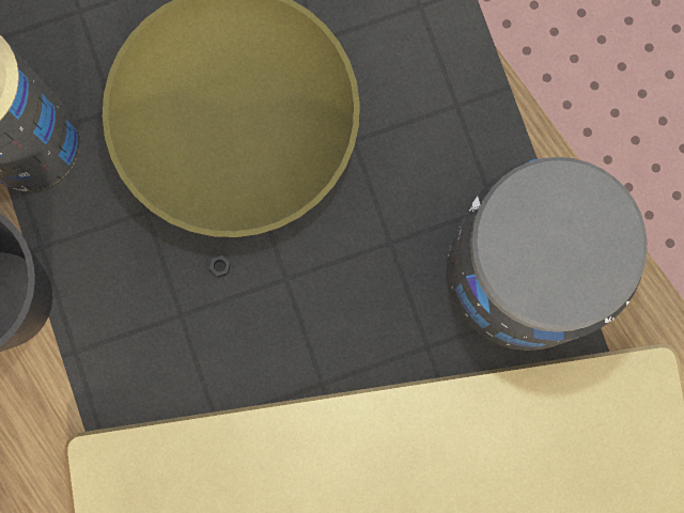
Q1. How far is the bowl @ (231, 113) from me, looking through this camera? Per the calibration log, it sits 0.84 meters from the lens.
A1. 0.84 meters

